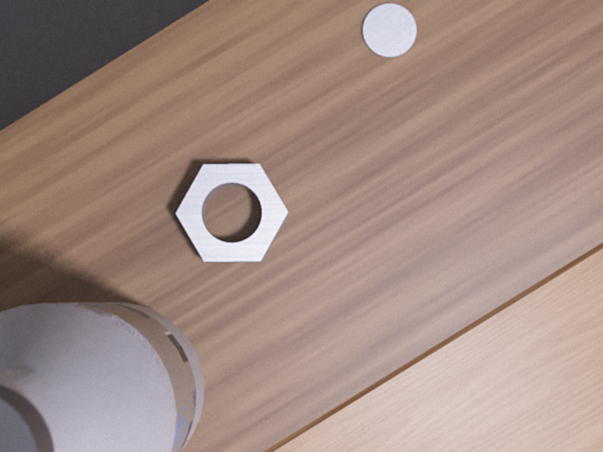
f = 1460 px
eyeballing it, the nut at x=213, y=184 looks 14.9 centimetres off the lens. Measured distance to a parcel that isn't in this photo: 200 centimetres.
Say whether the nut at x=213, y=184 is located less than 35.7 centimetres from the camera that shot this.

No.

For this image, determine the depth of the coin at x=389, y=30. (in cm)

49.9 centimetres.

